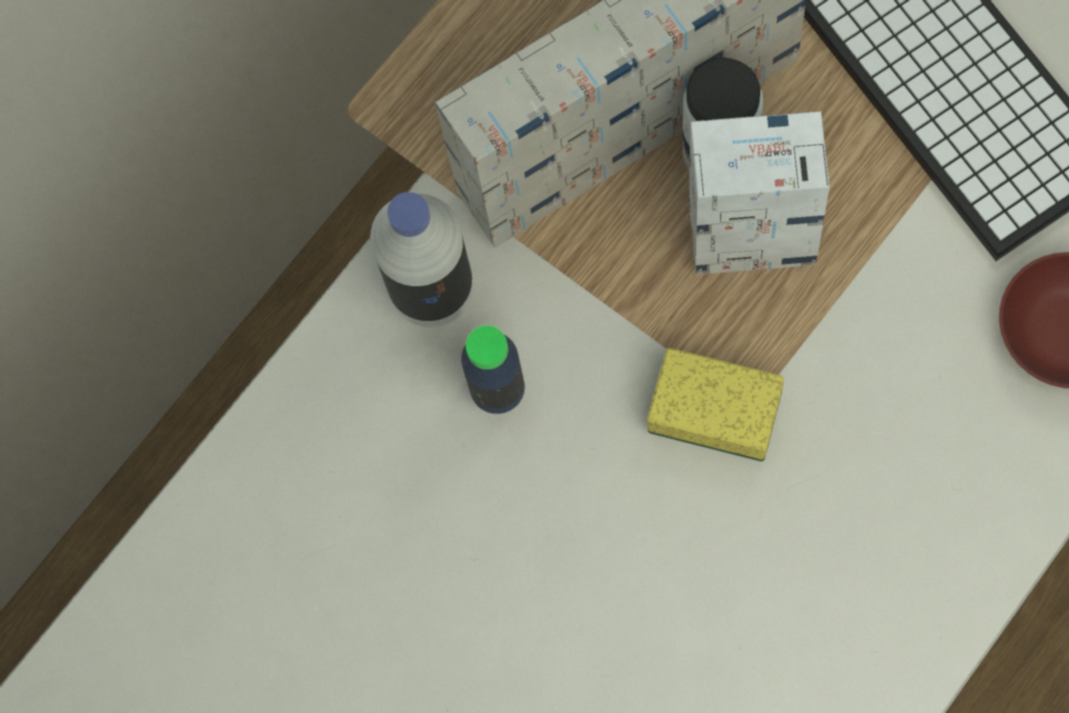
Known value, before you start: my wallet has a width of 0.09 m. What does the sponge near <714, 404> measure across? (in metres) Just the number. 0.07
